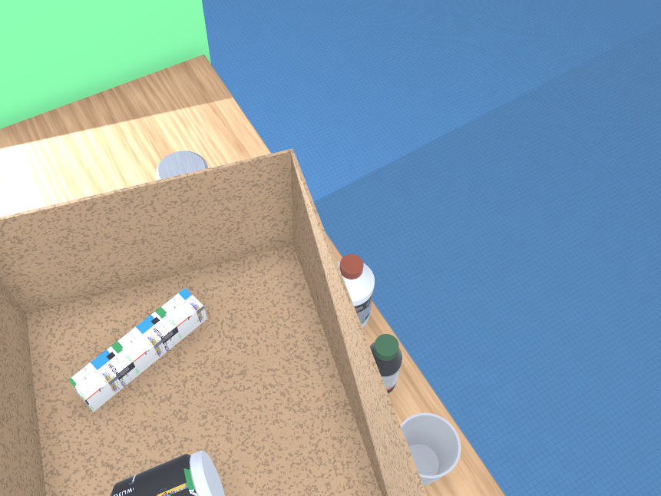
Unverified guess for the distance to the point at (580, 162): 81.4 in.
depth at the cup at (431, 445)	36.4 in
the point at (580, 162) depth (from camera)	84.1 in
